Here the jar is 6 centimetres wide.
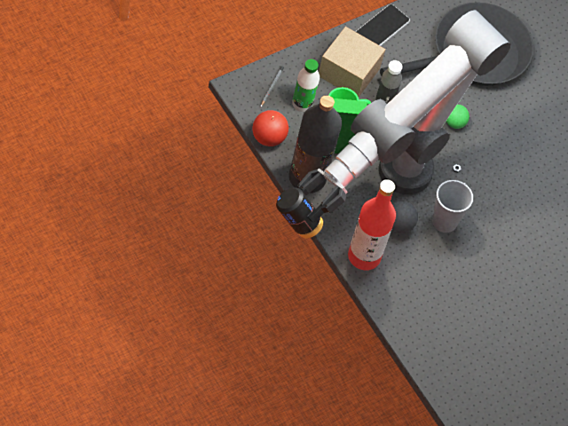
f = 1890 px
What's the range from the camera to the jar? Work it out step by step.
True span ≈ 6.0 cm, as given
Edge pixels: (288, 222), (311, 204)
Span in the image = √((311 - 288)² + (222 - 204)²) = 29 px
Distance from the camera = focal length · true span / span in the image = 1890 · 6.0 / 29 = 391.0 cm
